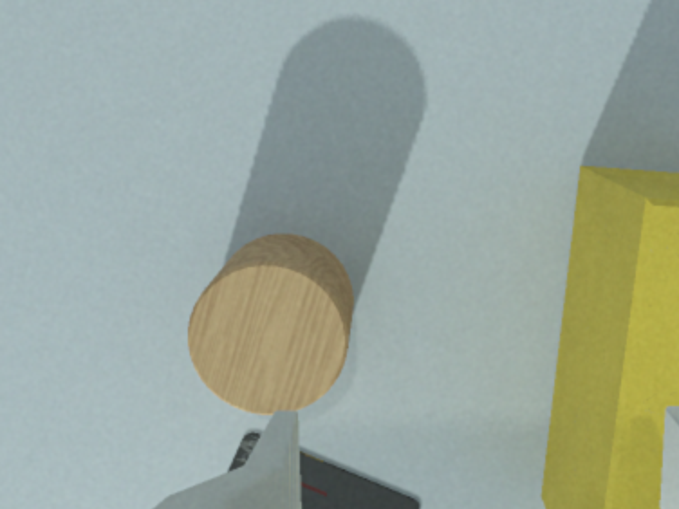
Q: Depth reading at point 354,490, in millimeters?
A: about 229 mm
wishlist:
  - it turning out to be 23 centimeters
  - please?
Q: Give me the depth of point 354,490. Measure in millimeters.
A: about 229 mm
